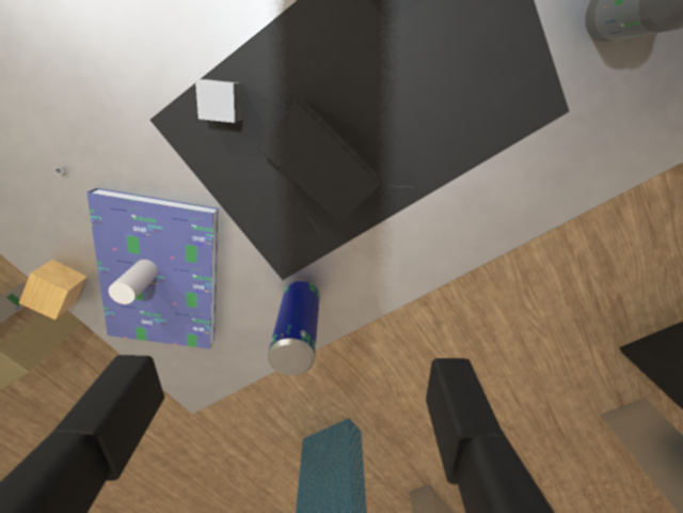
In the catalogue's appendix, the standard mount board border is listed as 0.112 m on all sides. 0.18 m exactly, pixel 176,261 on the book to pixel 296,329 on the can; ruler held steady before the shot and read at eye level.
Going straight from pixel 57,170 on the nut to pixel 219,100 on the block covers 0.218 m.
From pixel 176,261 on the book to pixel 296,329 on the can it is 0.18 m.
